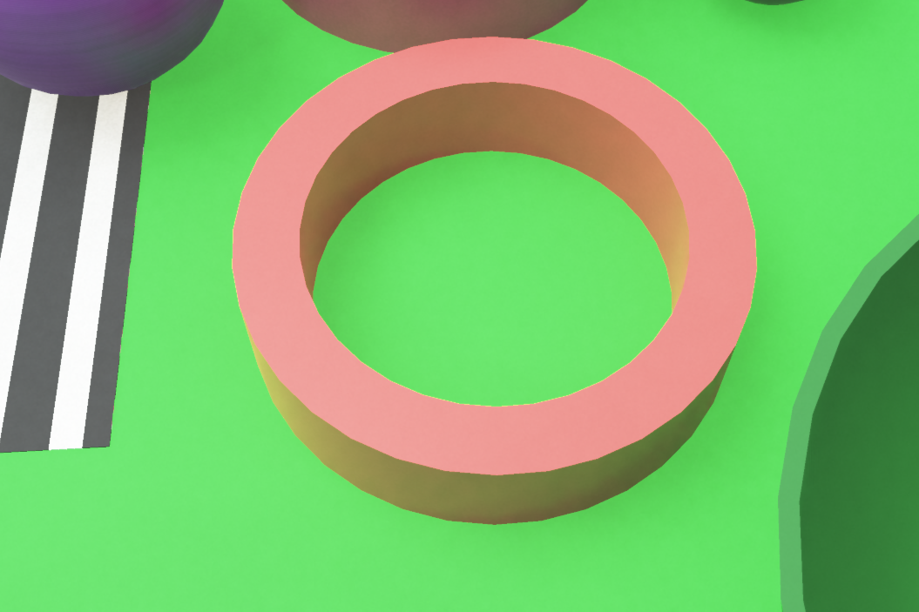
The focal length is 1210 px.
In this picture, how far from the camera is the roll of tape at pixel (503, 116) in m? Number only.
0.266
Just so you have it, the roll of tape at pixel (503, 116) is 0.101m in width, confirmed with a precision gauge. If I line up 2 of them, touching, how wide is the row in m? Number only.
0.202
